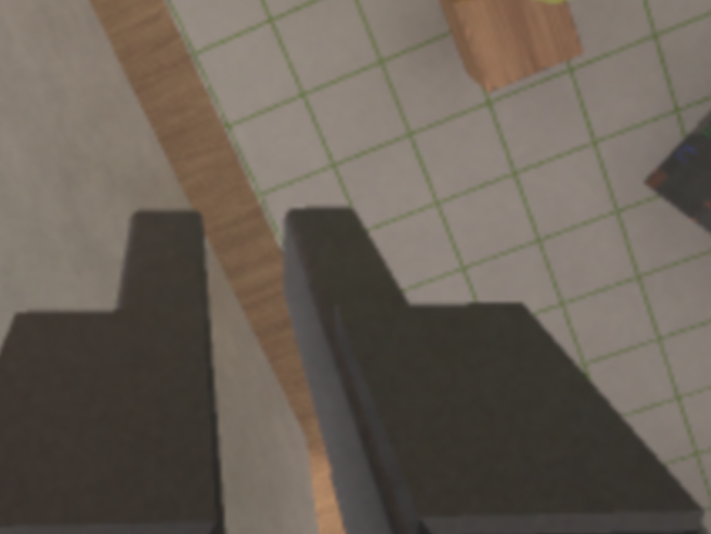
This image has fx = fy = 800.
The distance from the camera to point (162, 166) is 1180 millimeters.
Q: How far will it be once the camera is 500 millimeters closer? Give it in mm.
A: 680
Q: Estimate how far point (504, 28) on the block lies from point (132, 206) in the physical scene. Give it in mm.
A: 770
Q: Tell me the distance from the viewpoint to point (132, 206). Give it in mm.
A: 950
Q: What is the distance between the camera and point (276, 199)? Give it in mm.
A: 294
